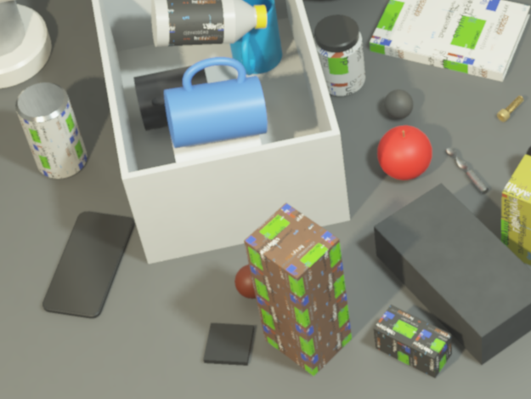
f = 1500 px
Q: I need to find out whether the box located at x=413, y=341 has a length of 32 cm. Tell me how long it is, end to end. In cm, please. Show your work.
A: Distance from the camera ≈ 176.8 cm
Endpoints: (377, 323), (448, 358)
Size in pixels = √((448 - 377)² + (358 - 323)²) = 79 px
True size = distance from the camera × size in pixels / focal length = 176.8 × 79 / 1500 = 9.3 cm
